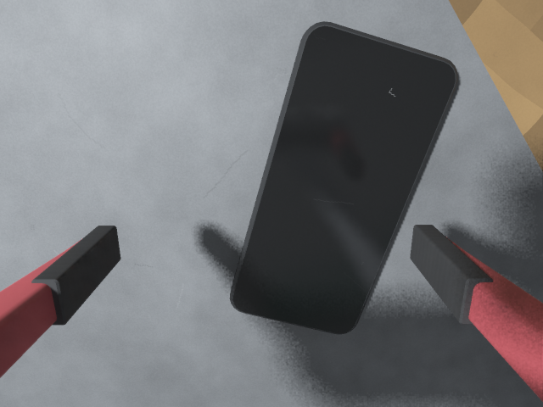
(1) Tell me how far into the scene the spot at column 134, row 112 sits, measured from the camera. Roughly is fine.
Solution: The z-distance from the camera to the spot at column 134, row 112 is 7 inches.
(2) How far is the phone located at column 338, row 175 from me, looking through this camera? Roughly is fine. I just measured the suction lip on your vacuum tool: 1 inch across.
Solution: Measured from the camera, the phone located at column 338, row 175 is 7 inches away.
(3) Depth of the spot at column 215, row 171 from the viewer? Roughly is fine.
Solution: The z-distance from the camera to the spot at column 215, row 171 is 8 inches.
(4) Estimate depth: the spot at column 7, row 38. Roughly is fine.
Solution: The camera is separated from the spot at column 7, row 38 by 7 inches.
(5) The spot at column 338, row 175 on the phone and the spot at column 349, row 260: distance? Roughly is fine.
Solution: Going straight from the spot at column 338, row 175 on the phone to the spot at column 349, row 260 covers 2 inches.
